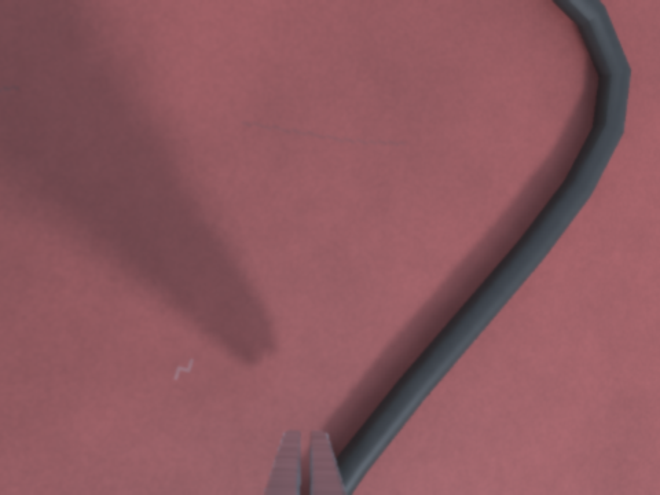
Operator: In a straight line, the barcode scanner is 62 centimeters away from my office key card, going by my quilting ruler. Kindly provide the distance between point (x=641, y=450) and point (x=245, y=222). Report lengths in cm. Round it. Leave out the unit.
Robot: 11
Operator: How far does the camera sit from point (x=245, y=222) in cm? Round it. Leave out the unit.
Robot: 14
